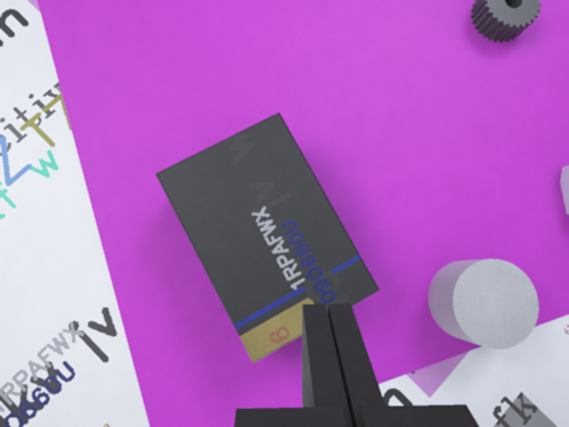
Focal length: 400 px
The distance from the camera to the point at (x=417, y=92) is 0.172 m.
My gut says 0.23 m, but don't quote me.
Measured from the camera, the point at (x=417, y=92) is 0.172 m away.
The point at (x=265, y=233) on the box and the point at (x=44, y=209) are 0.092 m apart.
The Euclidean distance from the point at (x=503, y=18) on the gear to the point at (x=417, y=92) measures 0.045 m.
